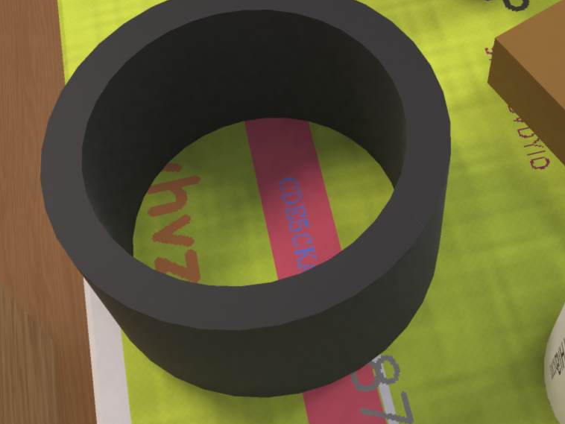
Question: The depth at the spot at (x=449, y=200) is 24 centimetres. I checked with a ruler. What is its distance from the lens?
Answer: 24 centimetres

